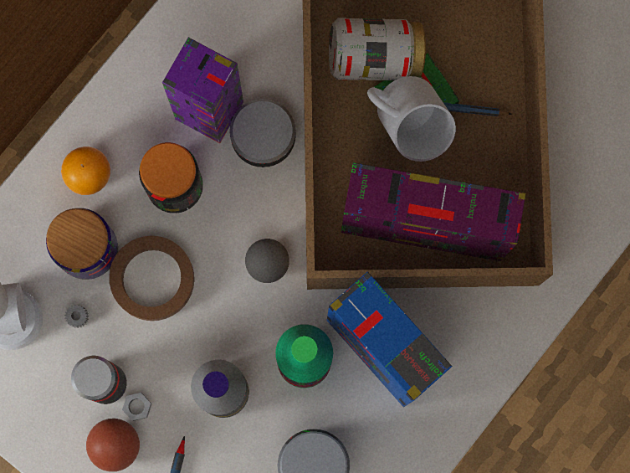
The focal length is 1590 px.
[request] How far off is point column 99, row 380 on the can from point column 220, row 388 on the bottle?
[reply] Around 0.16 m
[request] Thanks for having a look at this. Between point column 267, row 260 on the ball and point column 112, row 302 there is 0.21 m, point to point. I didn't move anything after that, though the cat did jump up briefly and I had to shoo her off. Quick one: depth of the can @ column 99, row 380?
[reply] Around 1.87 m
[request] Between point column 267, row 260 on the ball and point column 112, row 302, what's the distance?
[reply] 0.21 m
